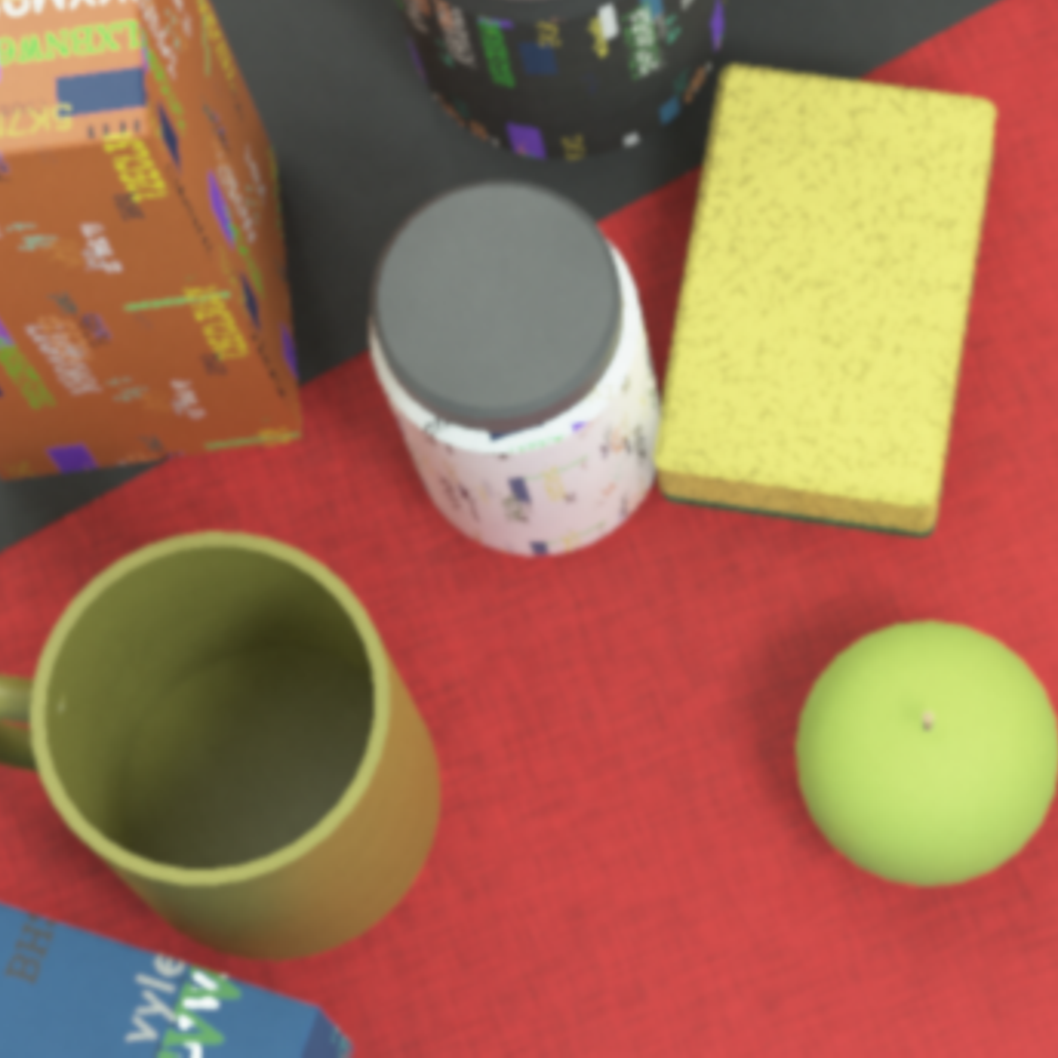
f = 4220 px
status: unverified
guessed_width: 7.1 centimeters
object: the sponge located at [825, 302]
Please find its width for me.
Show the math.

Distance from the camera: about 100.9 cm
Endpoints: (687, 279), (964, 322)
Apparent span = sqrt((964 - 687)^2 + (322 - 279)^2) = 280 px
True span = distance from the camera * apparent span / focal length = 100.9 * 280 / 4220 = 6.7 cm
